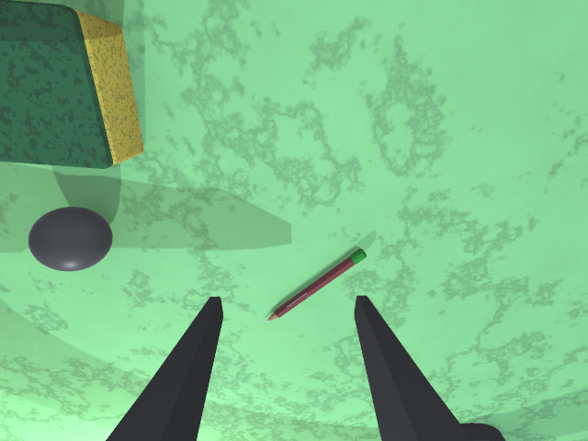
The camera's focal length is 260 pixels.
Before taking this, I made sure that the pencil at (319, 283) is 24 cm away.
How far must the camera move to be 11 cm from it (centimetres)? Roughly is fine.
That comes to 13 cm.
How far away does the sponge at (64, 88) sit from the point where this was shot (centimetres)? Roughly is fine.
14 cm.
